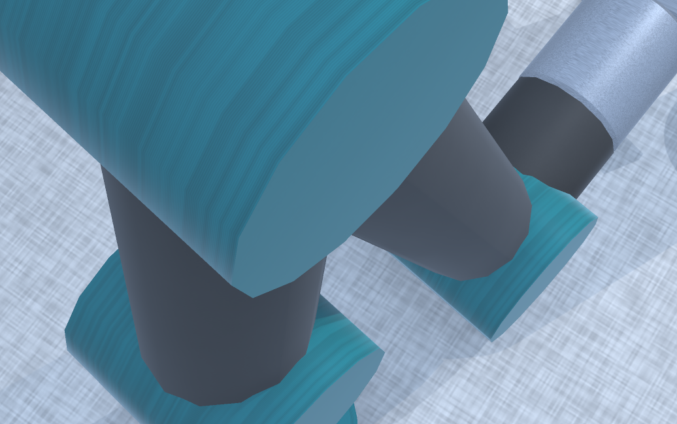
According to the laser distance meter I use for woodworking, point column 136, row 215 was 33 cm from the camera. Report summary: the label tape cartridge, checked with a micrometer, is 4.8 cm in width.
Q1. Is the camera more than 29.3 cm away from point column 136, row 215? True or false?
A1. true

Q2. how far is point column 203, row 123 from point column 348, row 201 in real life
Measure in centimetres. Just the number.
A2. 6.6

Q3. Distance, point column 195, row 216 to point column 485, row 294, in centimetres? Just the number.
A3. 42.9

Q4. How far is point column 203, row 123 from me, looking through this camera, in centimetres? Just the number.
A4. 24.2

